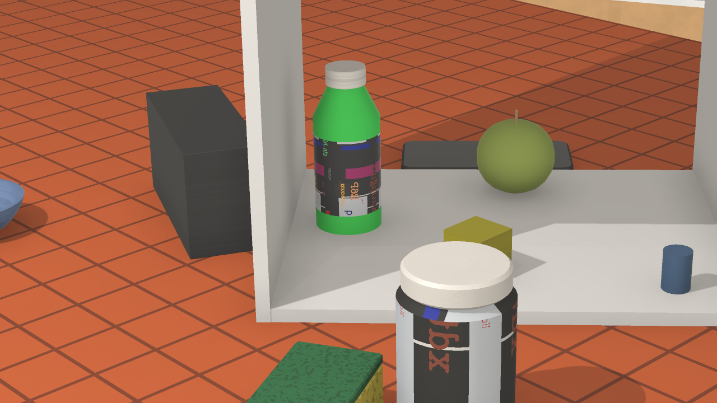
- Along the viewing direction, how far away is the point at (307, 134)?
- 52.2 inches
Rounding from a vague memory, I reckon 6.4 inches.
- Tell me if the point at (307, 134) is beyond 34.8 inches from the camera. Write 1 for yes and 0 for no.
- 1
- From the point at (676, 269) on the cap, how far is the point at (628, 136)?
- 13.7 inches
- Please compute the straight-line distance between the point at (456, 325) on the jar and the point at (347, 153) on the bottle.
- 11.8 inches
